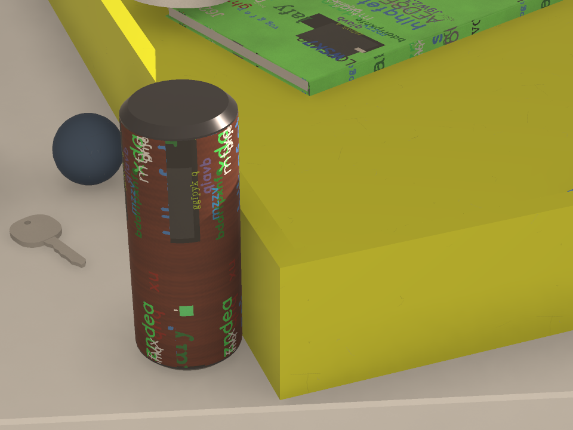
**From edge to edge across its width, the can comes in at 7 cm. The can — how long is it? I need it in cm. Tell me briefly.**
18.8 cm.

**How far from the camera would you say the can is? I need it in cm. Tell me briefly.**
79.4 cm from the camera.

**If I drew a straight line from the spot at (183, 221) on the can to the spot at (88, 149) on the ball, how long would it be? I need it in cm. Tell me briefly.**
25.3 cm

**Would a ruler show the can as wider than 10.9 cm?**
No.

